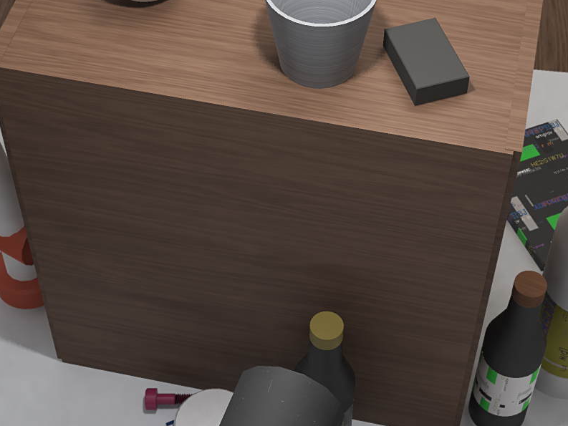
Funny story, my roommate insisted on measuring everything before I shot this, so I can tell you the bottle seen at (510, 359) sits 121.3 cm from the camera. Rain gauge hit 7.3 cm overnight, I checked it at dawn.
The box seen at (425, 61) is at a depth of 99.9 cm.
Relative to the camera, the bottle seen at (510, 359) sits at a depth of 121.3 cm.
